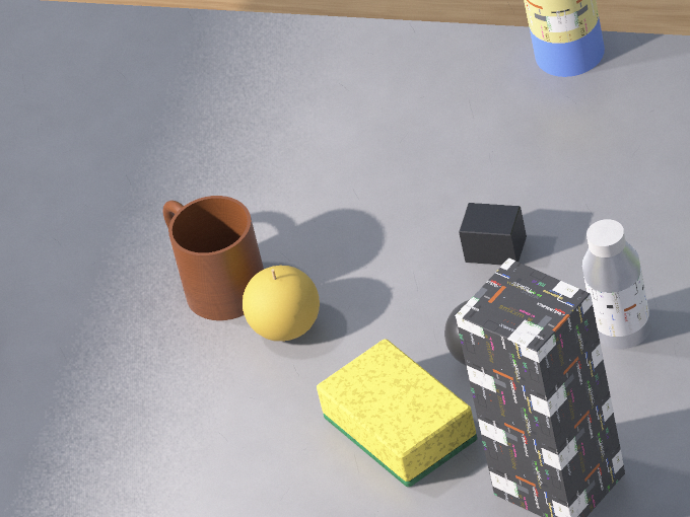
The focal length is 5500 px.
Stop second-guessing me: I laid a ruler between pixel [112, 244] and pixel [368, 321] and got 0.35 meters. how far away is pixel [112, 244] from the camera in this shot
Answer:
The depth is 6.45 meters.
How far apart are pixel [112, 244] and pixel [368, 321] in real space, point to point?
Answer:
0.35 meters
